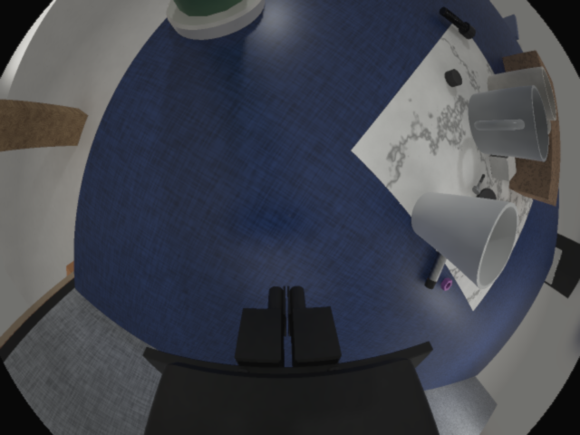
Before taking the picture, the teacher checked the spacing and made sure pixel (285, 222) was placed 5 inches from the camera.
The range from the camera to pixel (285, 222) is 5 inches.
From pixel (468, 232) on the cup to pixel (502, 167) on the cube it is 6 inches.
